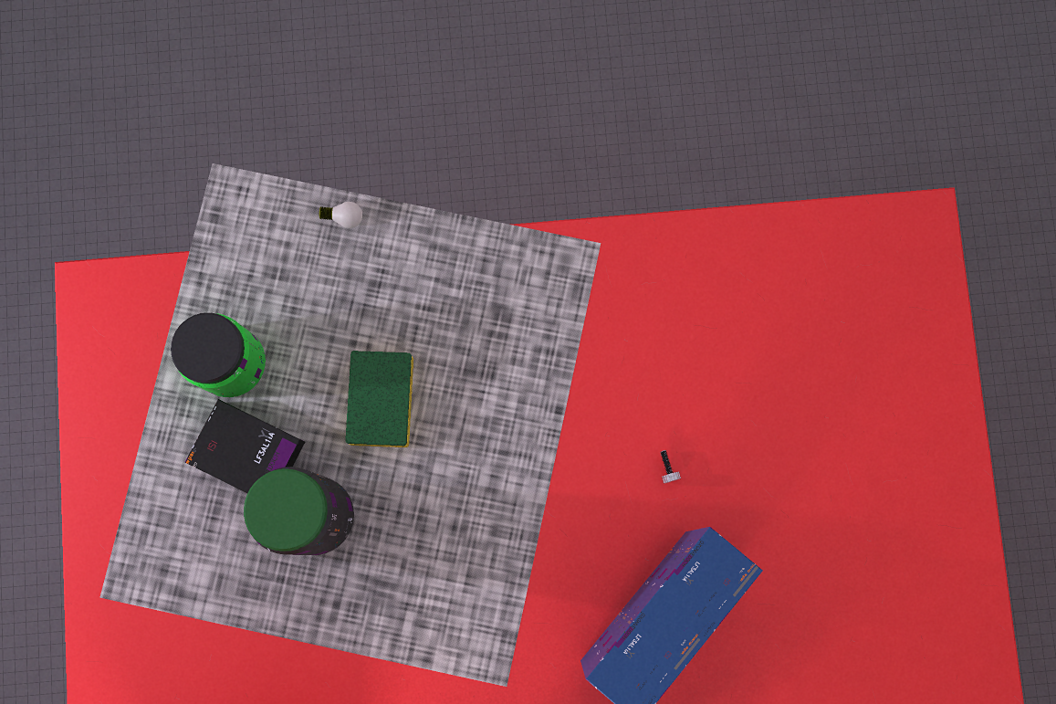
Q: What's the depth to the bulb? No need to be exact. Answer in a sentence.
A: Along the camera's viewing axis, the bulb is 51 in out.
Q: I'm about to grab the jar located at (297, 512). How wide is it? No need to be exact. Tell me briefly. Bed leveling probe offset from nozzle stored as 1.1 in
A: Measured across, the jar located at (297, 512) comes to 3 in.
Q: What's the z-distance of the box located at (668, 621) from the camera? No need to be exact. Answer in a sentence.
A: Along the camera's viewing axis, the box located at (668, 621) is 42 in out.
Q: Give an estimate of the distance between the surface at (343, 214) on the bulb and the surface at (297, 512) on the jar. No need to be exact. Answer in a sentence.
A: The direct distance between the surface at (343, 214) on the bulb and the surface at (297, 512) on the jar works out to 13 in.
